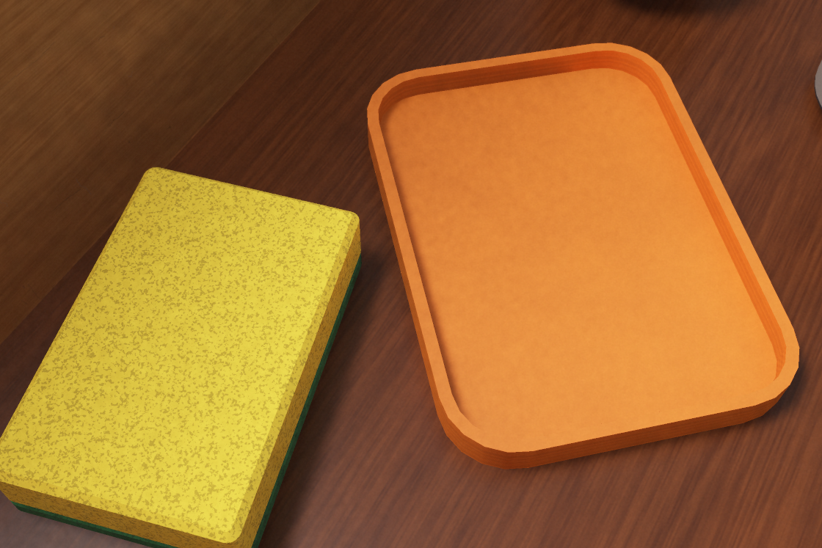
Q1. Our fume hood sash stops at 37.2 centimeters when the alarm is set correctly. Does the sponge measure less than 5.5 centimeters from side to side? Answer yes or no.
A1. No.

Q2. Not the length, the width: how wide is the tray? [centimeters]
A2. 10.5

